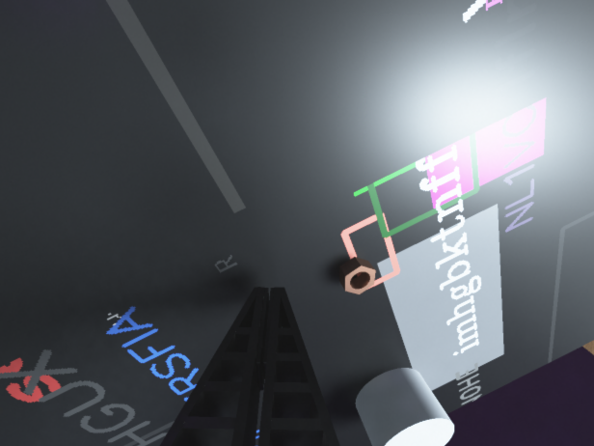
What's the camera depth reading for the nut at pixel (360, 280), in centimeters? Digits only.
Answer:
13.3
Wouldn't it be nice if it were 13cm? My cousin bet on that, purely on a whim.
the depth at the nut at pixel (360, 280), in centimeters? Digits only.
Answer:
13.3
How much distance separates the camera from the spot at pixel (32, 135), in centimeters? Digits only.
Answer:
8.3
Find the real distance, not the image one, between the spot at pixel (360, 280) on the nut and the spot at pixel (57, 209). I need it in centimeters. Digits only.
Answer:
10.9
